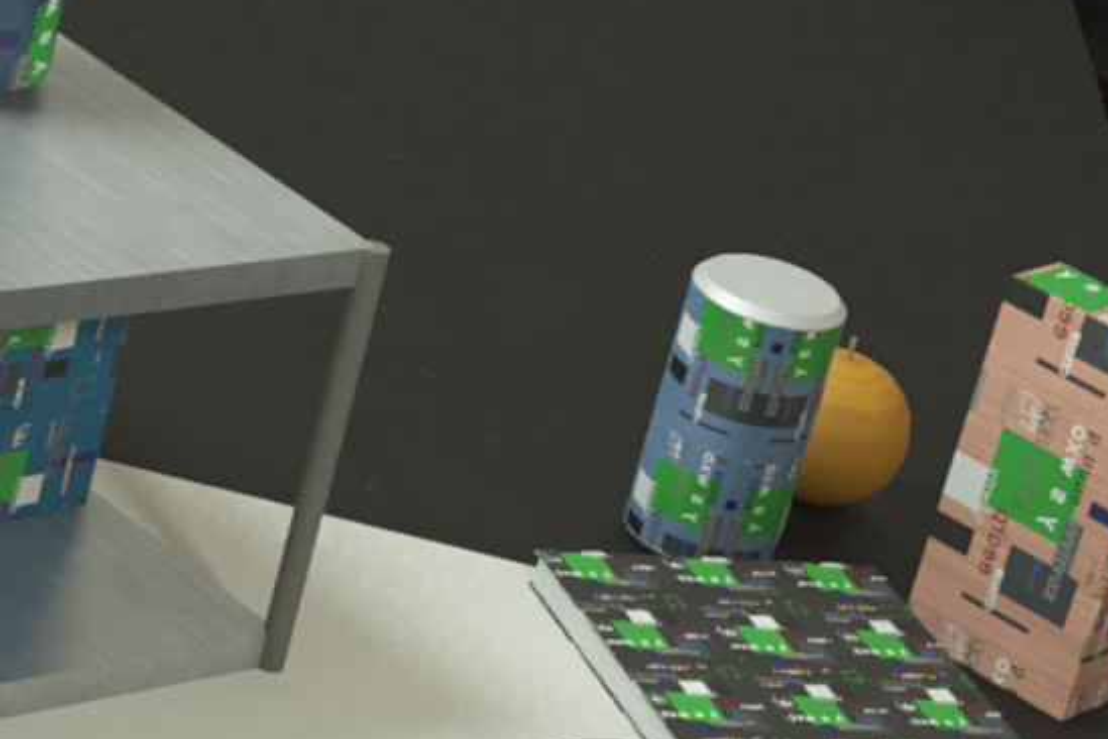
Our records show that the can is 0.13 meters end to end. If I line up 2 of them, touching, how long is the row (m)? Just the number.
0.26

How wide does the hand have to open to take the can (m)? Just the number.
0.07

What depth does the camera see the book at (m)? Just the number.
1.92

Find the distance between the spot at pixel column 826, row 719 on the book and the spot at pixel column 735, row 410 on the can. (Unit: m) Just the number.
0.16

